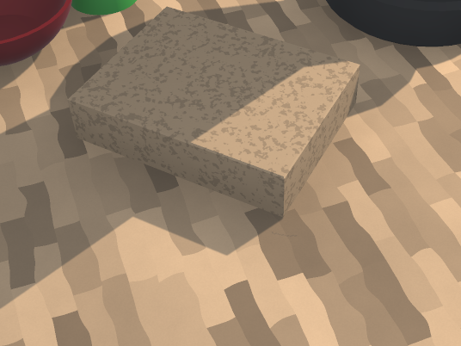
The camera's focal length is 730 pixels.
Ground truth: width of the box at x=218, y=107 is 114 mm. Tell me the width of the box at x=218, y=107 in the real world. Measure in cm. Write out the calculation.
Physical size ≈ 11.4 cm (as stated)
There's nothing to calculate: the width is 11.4 cm.
